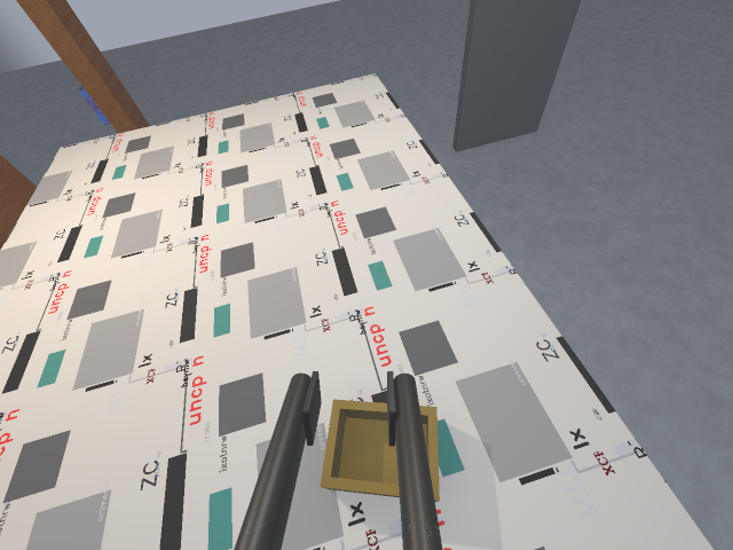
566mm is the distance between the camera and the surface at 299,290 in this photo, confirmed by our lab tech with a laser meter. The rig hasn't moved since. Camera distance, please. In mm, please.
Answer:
The camera is 566mm from the surface at 299,290.
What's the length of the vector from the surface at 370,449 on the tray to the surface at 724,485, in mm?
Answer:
Straight line: 1419mm.
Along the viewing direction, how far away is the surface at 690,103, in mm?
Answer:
It's 2320mm away.
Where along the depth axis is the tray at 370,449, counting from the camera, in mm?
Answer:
It's 403mm away.
